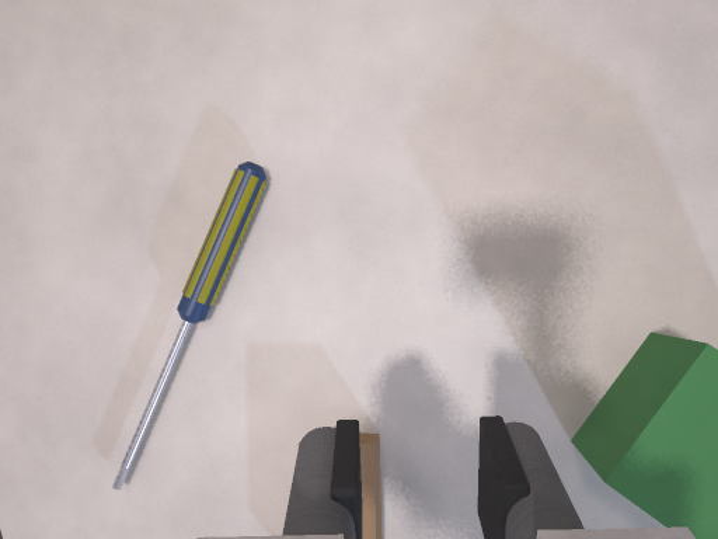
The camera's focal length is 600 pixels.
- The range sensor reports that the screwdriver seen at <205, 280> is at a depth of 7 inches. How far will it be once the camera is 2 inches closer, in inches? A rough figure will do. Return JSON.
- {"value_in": 5}
